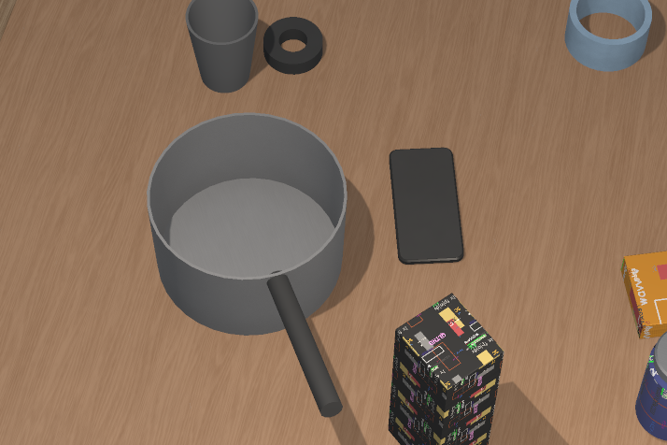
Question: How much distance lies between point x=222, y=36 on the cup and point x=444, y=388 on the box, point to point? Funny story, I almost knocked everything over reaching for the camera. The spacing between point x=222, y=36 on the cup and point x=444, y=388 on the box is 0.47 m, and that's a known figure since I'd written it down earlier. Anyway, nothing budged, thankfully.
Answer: I'll go with the given 0.47 m.

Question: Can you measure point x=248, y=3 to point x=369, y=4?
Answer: Straight line: 0.14 m.

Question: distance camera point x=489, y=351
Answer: Depth: 1.41 m.

